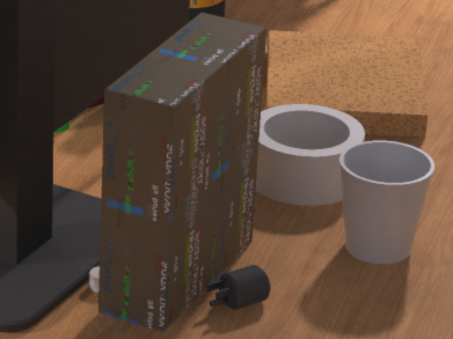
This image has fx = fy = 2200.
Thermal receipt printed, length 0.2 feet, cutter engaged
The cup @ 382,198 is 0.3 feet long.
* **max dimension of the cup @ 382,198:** 0.3 feet
